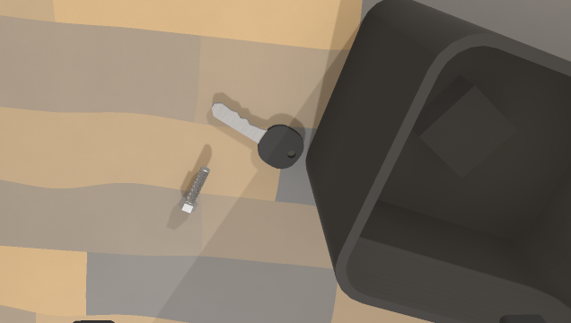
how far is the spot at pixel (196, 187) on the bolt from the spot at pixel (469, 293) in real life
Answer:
5.1 inches
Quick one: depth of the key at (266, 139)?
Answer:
9.8 inches
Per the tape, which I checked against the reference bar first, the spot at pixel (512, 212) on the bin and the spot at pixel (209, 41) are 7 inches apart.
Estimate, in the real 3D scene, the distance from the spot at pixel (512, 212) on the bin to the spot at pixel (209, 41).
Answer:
7 inches
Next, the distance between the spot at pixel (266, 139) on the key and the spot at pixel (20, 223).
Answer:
5.2 inches
